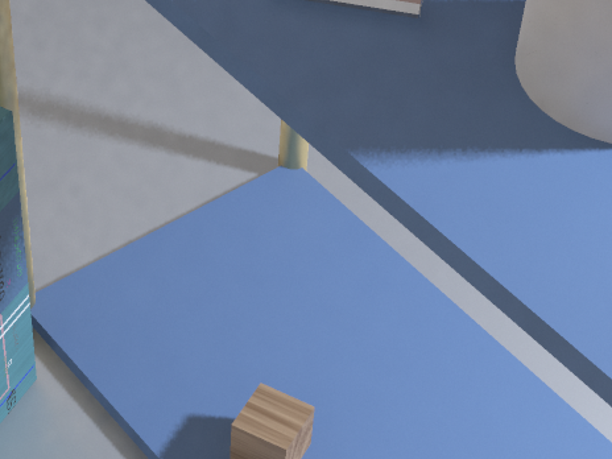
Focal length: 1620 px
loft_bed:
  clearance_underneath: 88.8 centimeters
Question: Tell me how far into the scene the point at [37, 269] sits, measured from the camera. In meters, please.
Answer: 0.968 m

